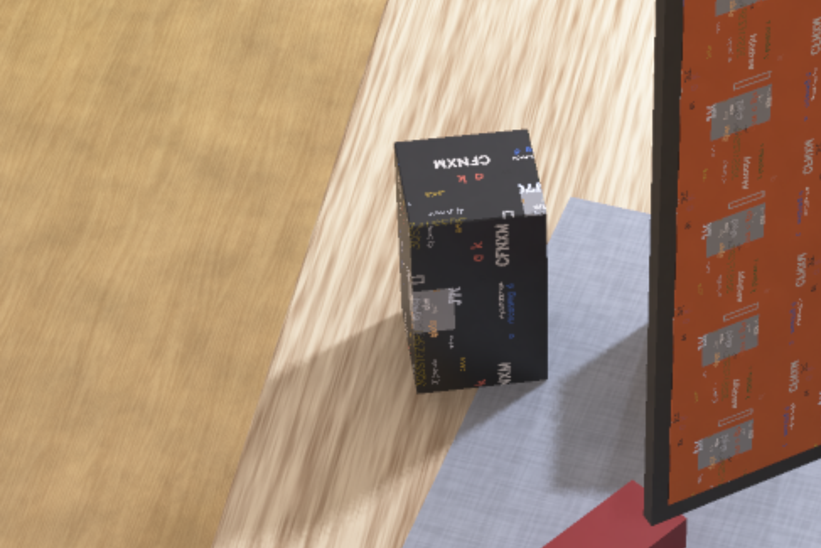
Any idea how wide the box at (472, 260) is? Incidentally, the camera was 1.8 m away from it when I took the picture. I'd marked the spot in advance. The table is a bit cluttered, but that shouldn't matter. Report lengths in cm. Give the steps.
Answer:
Depth = 180.0 cm (given)
Edge pixels: (401, 265), (547, 256)
Apparent size = √((547 − 401)² + (265 − 256)²) = 146 px
Focal length ≈ 3440 px
Physical size = depth × apparent size ÷ focal length = 180.0 × 146 ÷ 3440 = 7.6 cm
